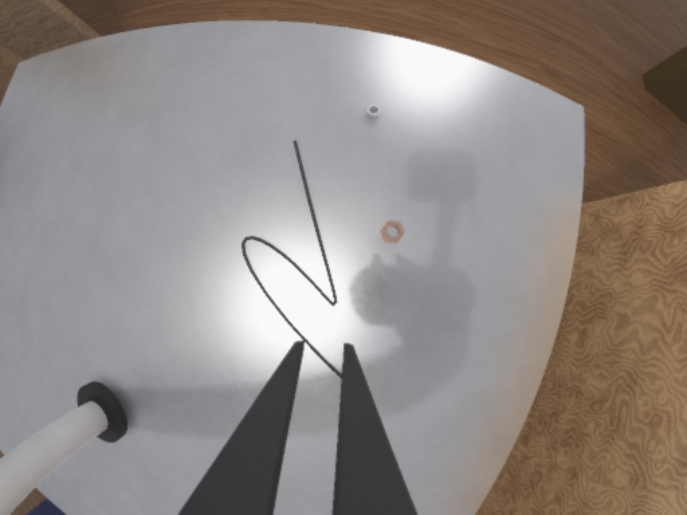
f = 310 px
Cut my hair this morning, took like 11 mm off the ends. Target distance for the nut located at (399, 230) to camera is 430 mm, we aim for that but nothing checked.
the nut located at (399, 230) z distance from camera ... 283 mm.
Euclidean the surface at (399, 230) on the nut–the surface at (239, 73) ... 253 mm.
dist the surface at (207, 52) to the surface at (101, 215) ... 243 mm.
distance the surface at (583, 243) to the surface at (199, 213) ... 797 mm.
